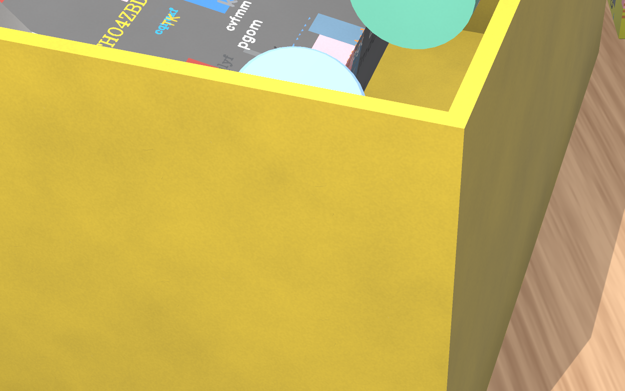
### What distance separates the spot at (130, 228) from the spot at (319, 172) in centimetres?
roughly 7 cm

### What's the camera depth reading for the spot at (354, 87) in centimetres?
41.9 cm or so.

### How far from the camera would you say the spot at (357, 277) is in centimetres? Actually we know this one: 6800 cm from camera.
It looks closer to 35.9 cm, so I'd double-check that 6800 cm.

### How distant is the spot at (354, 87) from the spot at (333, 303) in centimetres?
Roughly 8.3 cm.

